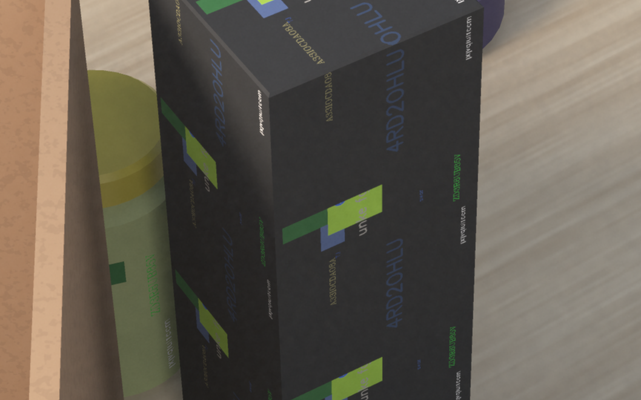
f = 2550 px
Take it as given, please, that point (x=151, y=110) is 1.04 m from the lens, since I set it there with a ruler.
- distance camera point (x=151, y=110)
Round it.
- 1.04 m.
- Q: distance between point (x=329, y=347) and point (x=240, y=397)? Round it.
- Approximately 0.06 m.
